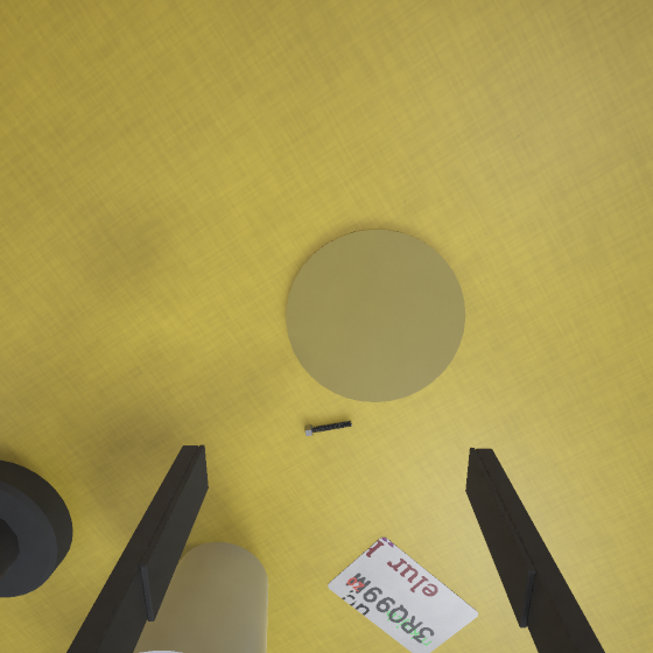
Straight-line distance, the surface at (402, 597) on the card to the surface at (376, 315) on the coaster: 19 centimetres.
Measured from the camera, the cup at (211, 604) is 25.7 centimetres away.
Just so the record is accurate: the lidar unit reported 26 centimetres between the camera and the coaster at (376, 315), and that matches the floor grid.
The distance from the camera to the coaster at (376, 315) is 26 centimetres.
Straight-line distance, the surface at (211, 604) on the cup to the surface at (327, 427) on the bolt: 11 centimetres.
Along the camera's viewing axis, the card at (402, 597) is 31.3 centimetres out.
